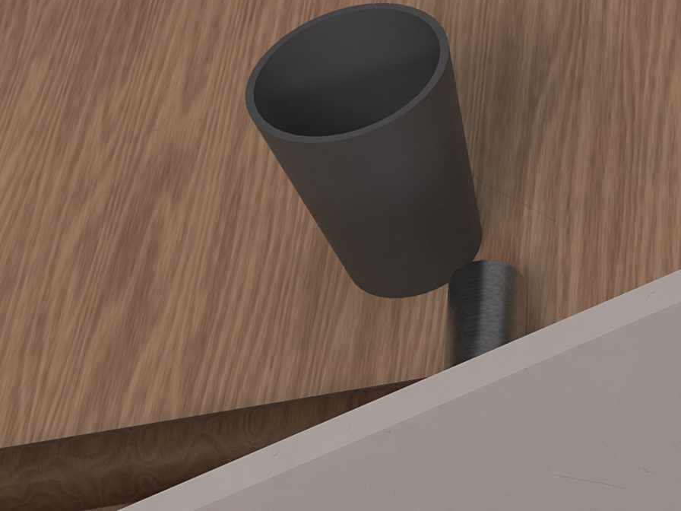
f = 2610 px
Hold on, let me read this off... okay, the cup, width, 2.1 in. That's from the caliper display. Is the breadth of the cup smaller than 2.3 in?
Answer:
Yes
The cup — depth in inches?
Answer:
29 in
